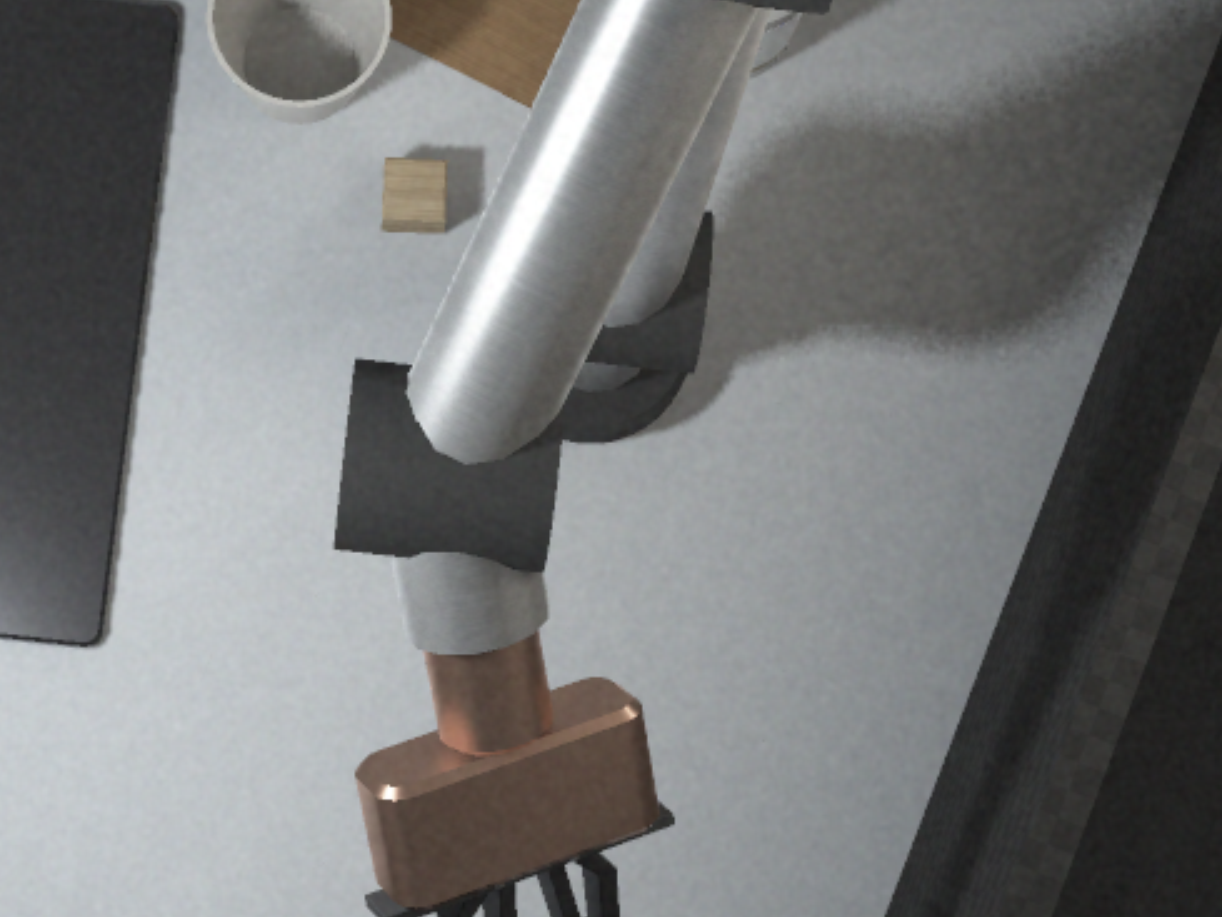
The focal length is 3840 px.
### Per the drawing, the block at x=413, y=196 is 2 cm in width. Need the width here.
It's 2 cm, as stated.

